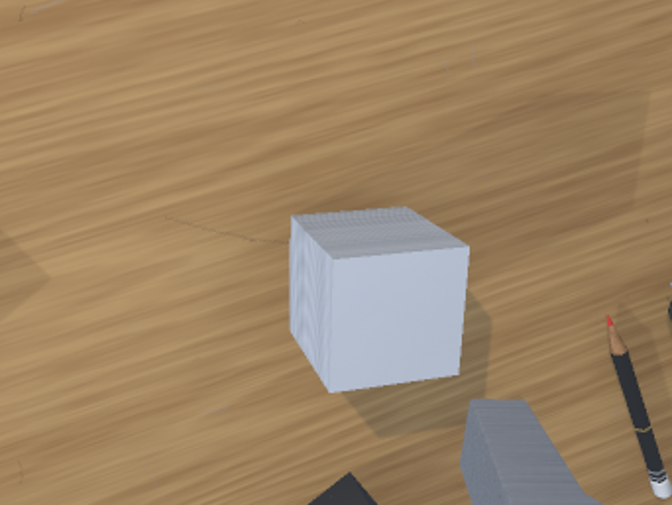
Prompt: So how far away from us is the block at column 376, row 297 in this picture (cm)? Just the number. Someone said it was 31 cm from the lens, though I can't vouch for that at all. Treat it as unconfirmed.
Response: 22.3

